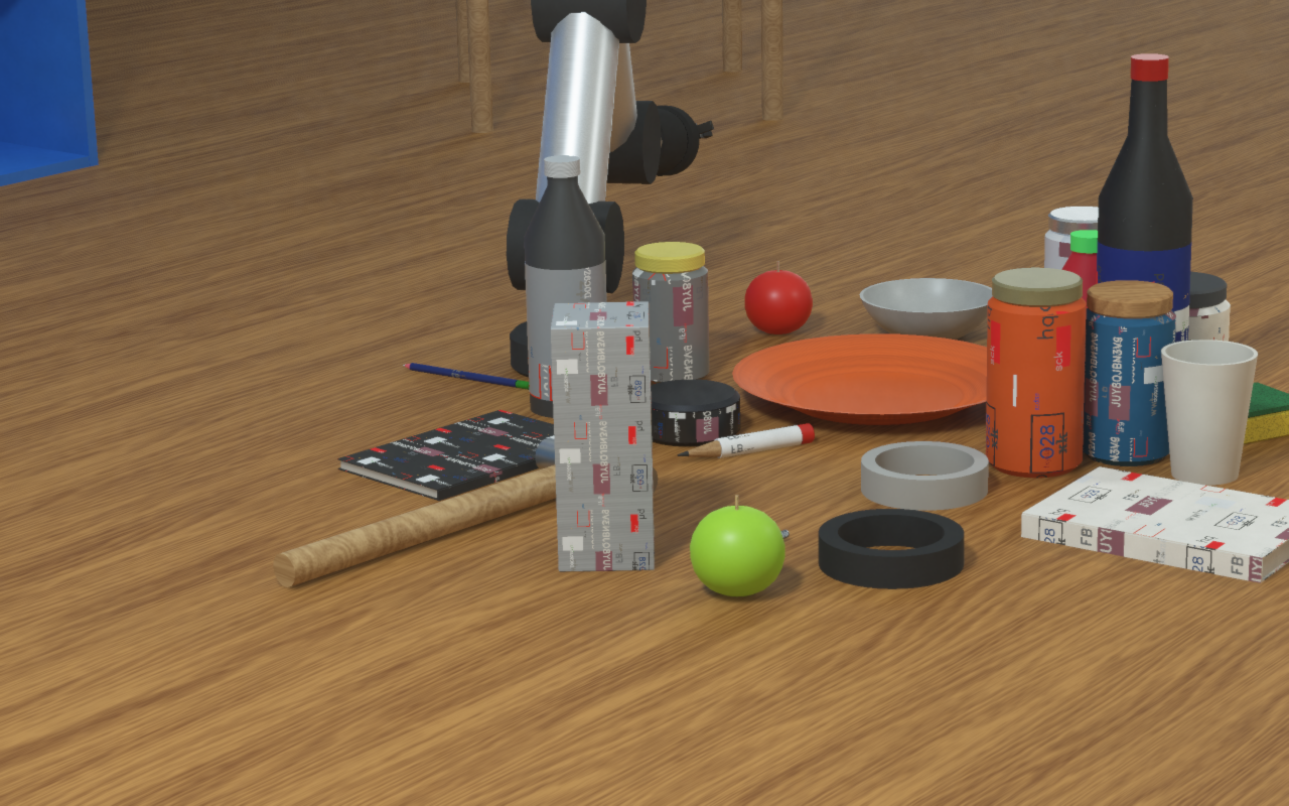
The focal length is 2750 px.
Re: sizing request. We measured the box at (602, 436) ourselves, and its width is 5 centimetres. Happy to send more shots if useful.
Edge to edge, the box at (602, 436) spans 5 centimetres.
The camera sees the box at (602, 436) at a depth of 142 centimetres.
